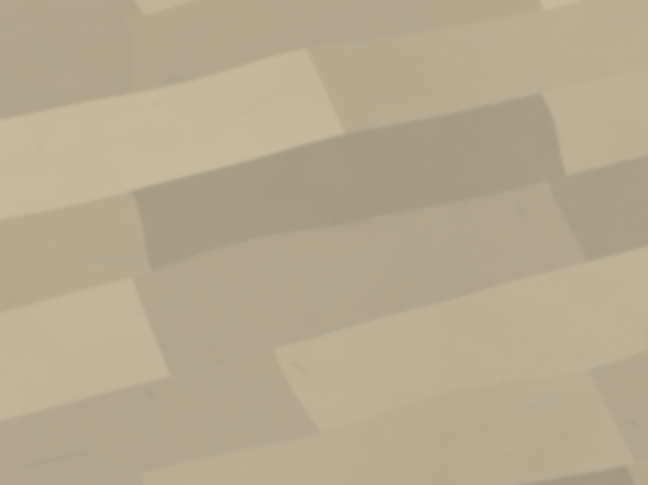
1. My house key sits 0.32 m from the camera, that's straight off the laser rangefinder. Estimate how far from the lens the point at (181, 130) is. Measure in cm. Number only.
84.1
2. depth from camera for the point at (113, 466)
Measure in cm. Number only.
75.9
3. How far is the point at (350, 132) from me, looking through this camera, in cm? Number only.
83.8
